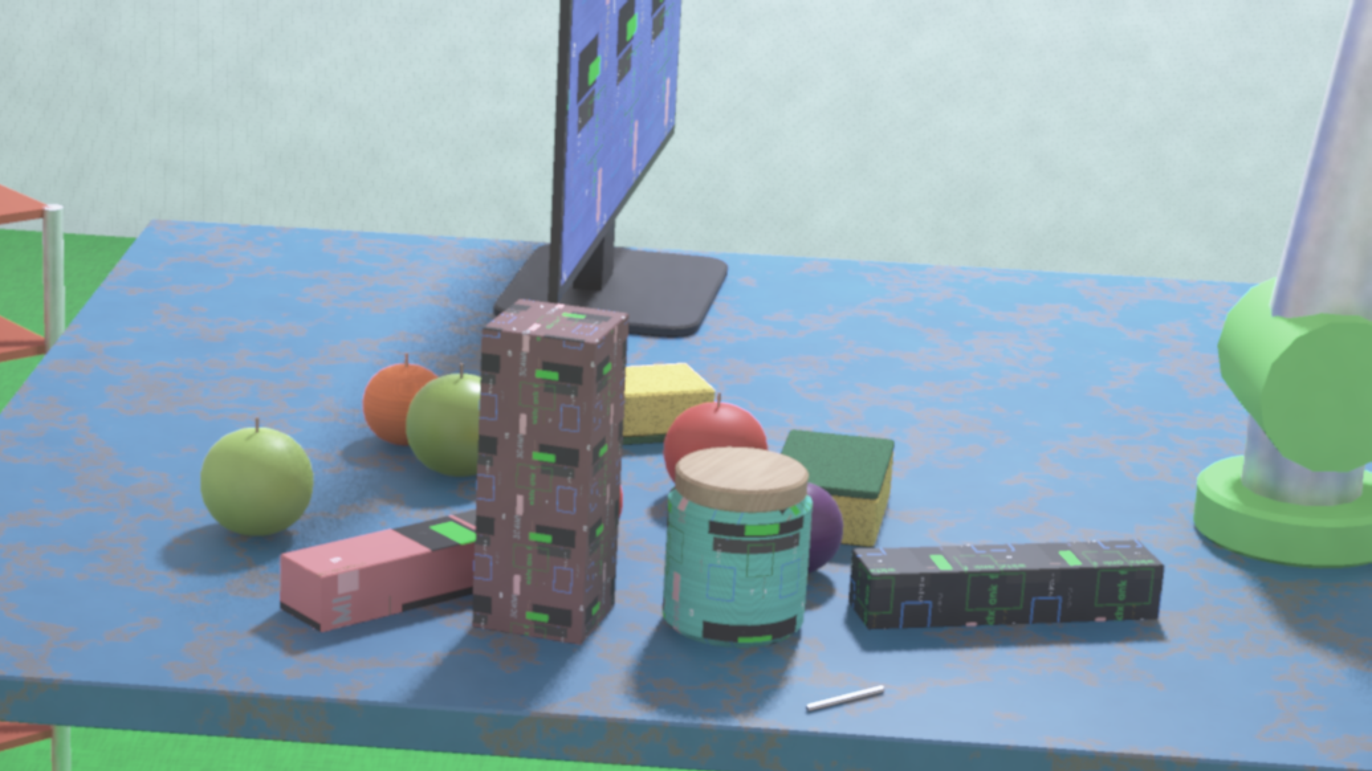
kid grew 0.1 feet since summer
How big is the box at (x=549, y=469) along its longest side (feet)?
About 0.7 feet
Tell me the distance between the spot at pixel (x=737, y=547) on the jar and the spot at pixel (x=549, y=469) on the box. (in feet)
About 0.4 feet
